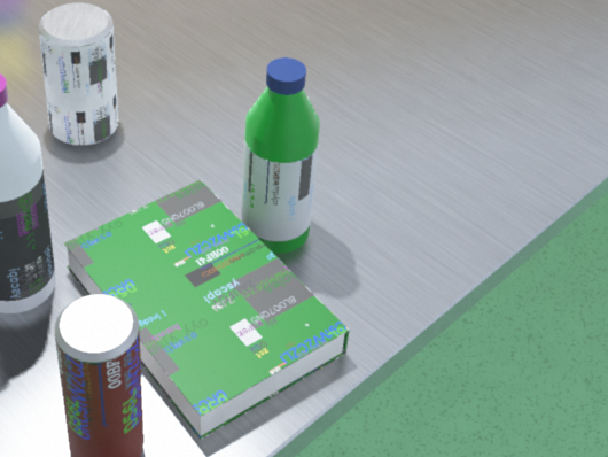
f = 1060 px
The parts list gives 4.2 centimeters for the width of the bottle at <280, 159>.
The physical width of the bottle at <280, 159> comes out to 4.2 centimeters.
